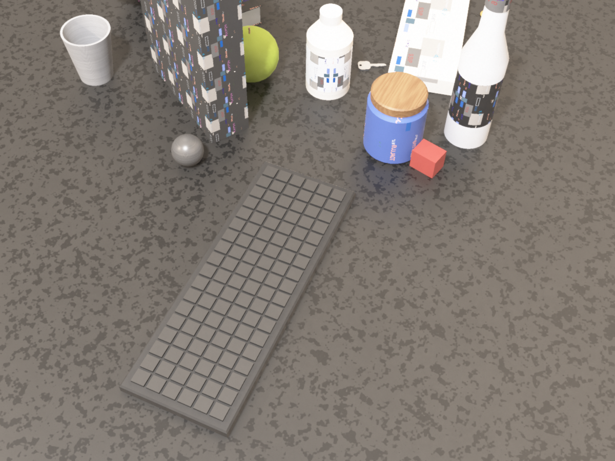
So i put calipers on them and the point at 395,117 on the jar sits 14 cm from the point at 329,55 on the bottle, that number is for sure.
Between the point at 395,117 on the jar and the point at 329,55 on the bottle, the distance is 14 cm.
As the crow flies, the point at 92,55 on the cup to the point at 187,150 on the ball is 20 cm.
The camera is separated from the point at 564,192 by 99 cm.
